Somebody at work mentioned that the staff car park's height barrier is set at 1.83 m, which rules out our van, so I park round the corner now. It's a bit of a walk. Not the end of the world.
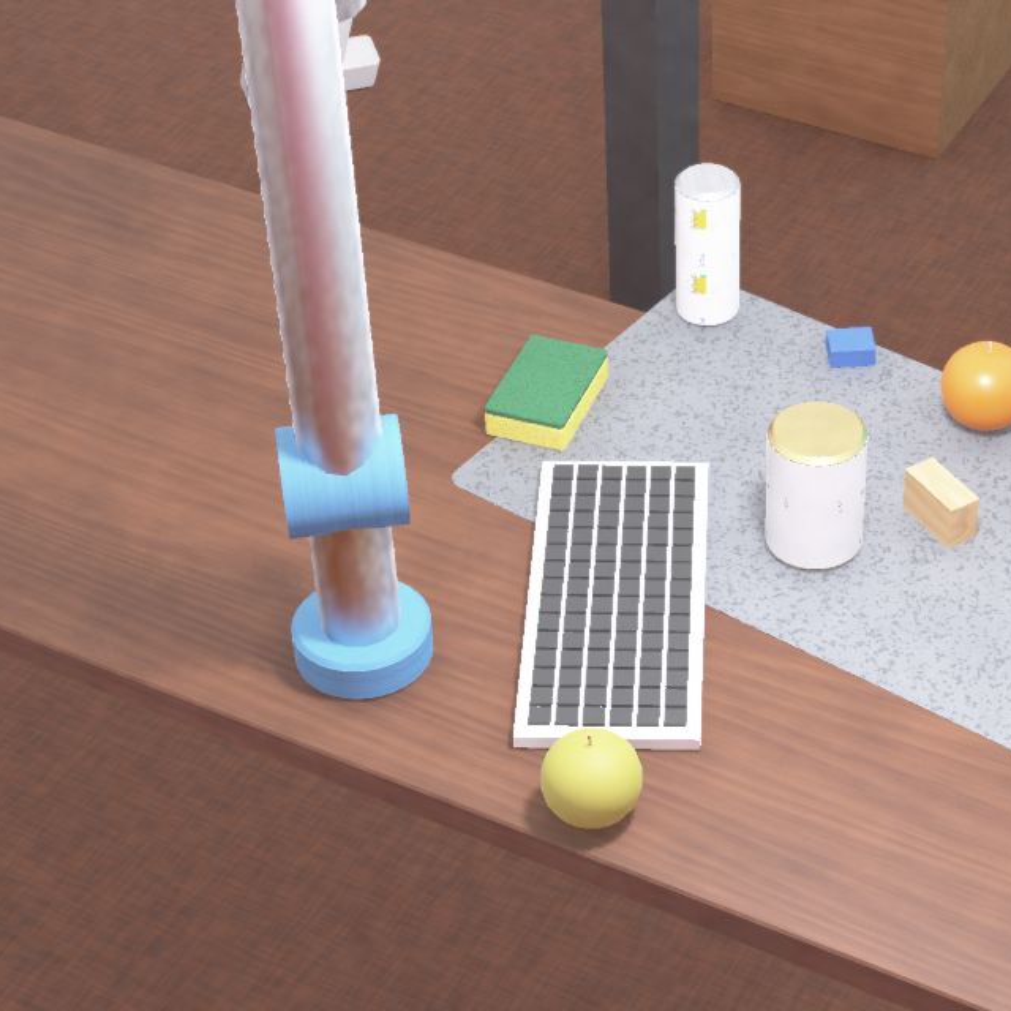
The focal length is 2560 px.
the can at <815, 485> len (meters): 0.13
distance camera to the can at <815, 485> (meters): 1.87
